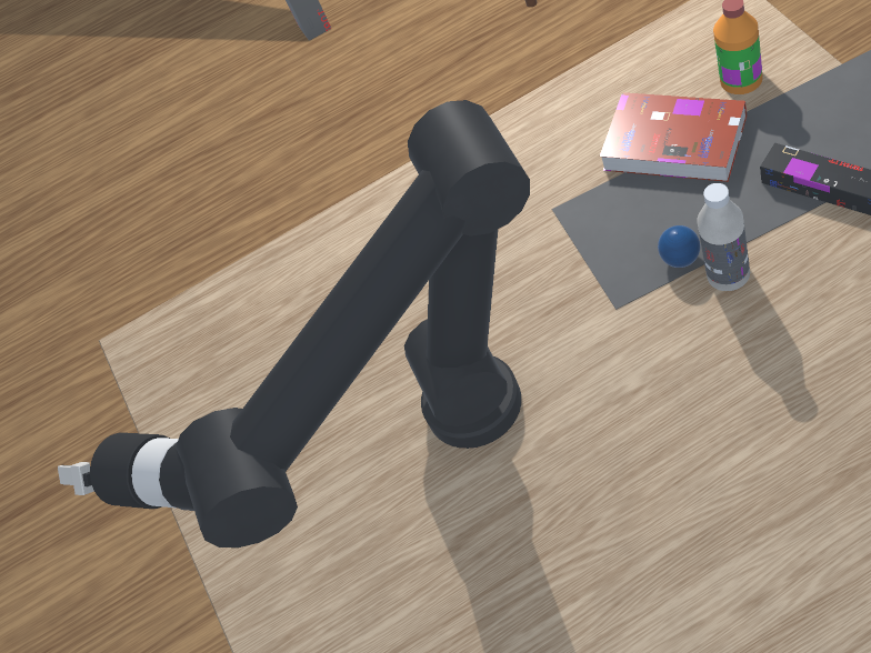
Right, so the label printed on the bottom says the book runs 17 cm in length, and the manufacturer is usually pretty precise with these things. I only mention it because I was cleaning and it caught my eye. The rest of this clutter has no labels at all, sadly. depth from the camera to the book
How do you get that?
Real span ≈ 17.0 cm (given)
Edge pixels: (609, 130), (739, 141)
Apparent span = √((739 − 609)² + (141 − 130)²) = 130 px
Focal length ≈ 1210 px
Distance = focal length × real span / apparent span = 1210 × 17.0 / 130 = 158.2 cm
